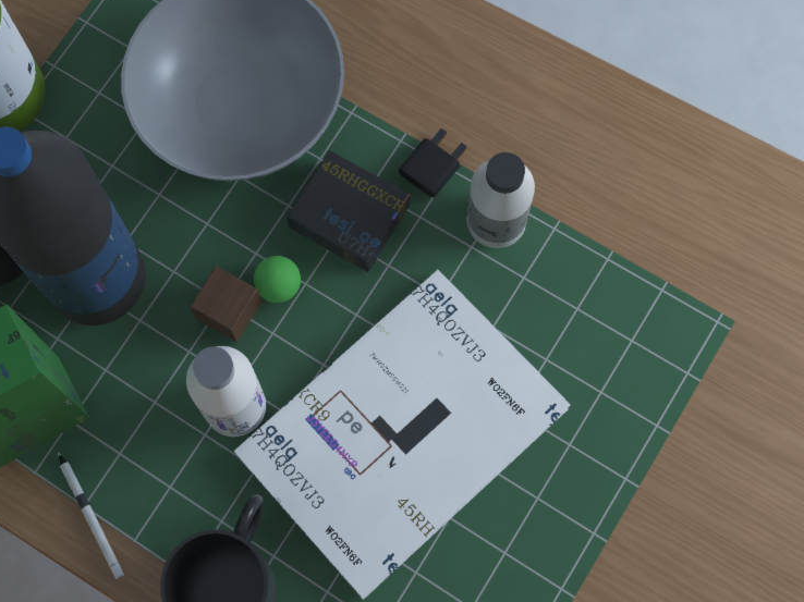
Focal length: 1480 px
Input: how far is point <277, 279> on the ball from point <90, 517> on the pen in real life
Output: Approx. 248 mm.
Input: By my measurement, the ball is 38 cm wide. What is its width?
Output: Roughly 38 mm. The 38 cm figure must have the wrong number or unit.
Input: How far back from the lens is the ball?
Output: Approx. 1230 mm.
